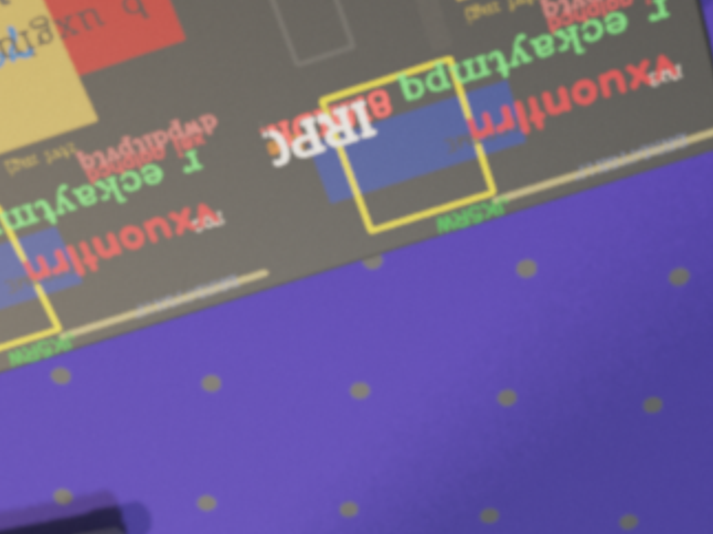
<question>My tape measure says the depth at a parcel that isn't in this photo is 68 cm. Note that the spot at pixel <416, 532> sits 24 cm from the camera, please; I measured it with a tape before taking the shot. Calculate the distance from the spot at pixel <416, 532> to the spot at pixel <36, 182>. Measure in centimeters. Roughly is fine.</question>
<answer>11</answer>
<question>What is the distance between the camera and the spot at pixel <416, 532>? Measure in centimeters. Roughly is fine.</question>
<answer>24</answer>
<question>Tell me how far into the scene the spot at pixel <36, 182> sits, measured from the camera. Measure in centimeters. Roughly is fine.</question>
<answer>16</answer>
